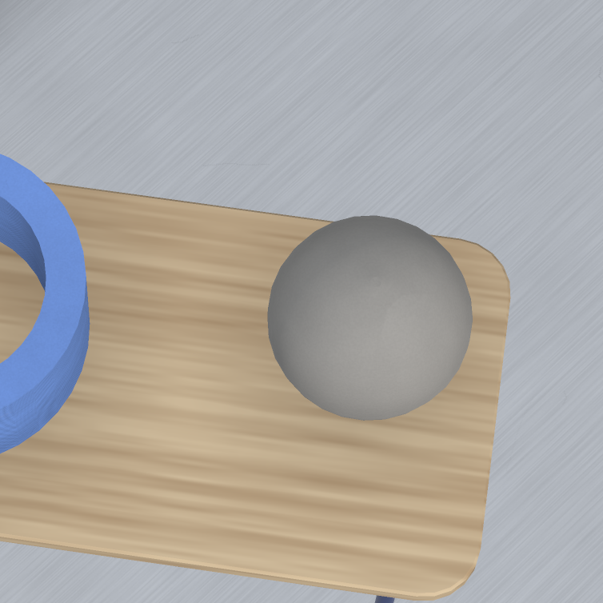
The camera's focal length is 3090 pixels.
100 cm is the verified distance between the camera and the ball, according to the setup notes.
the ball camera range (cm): 100
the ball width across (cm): 6.7
